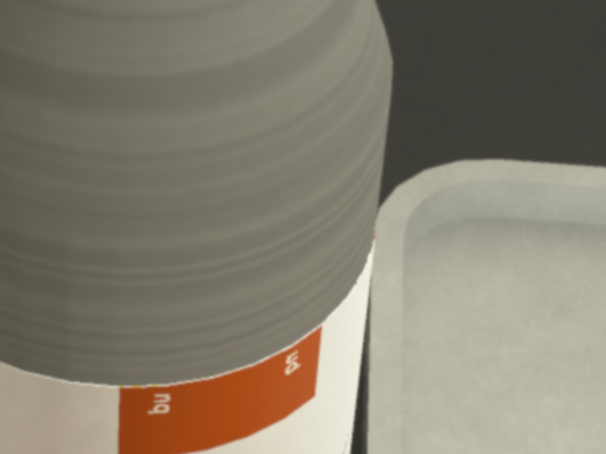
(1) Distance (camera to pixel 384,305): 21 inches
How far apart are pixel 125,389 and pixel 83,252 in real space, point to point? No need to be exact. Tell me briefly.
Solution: I get 1 inch.
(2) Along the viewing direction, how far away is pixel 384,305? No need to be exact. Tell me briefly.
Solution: You said it's 21 inches.
